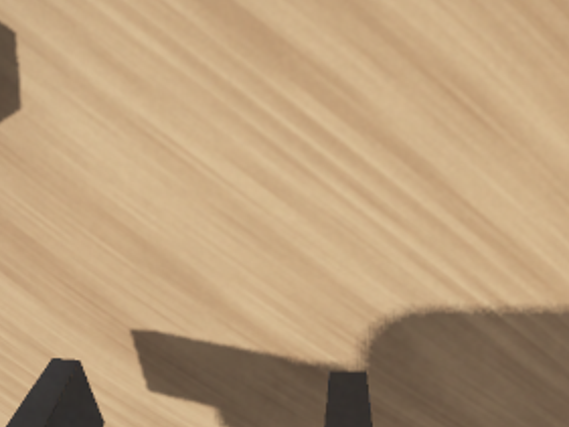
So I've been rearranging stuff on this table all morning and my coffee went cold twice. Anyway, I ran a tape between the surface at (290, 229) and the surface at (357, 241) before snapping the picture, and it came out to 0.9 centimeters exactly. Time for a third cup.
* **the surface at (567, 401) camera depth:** 8.7 centimeters
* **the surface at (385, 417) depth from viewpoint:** 9.4 centimeters
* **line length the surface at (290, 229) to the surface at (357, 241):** 0.9 centimeters
